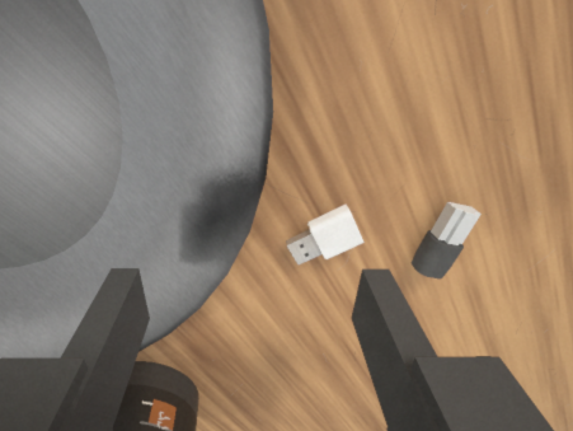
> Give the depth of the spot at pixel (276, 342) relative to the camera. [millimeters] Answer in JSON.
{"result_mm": 183}
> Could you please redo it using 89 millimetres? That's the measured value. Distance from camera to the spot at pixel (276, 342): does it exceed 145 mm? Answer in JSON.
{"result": false}
